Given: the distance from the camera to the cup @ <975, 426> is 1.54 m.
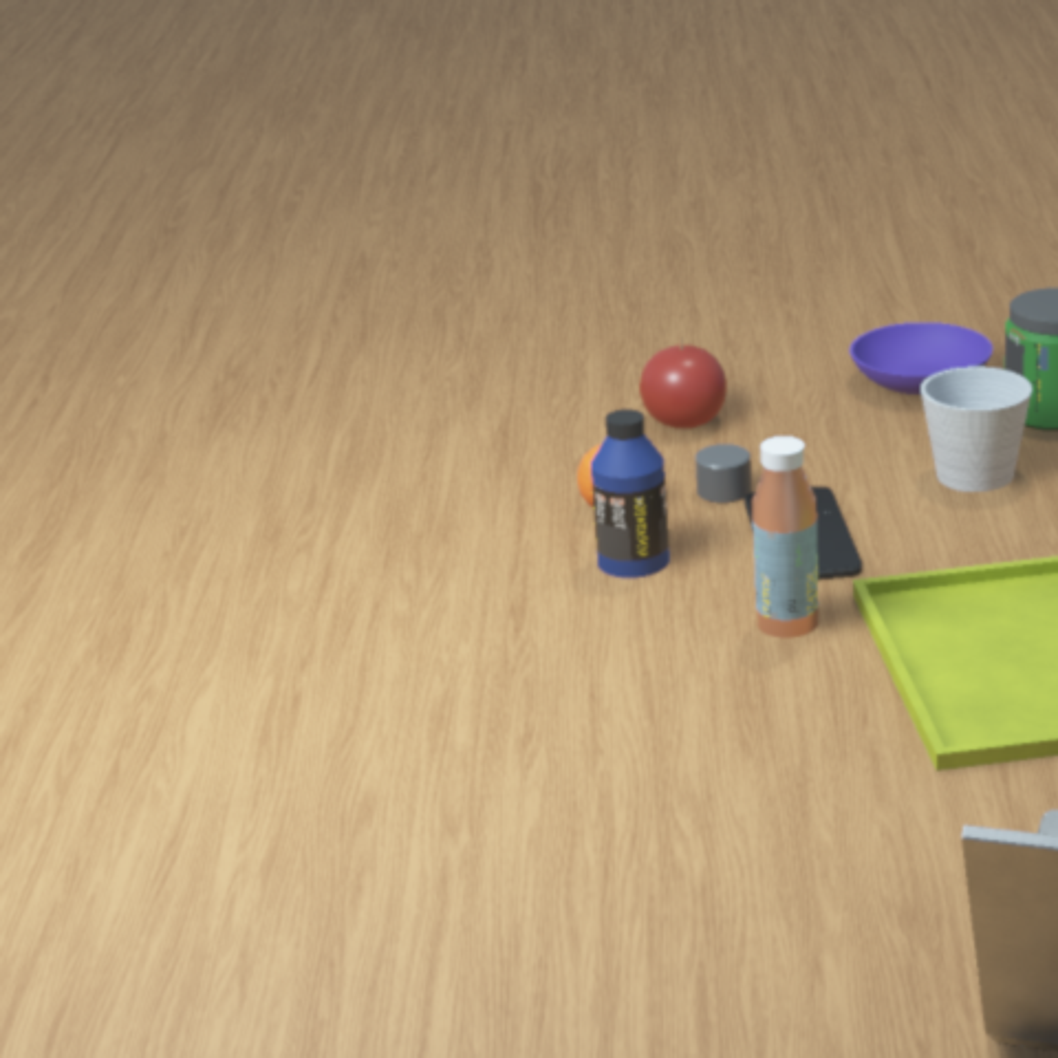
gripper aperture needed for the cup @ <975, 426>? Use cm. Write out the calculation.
Distance ~ 154.0 cm (your figure)
Endpoints: (929, 429), (1021, 429)
Span in pixels = 1021 - 929 = 92 px
Focal length ~ 2310 px
Physical span = distance * span in pixels / focal length = 154.0 * 92 / 2310 = 6.1 cm
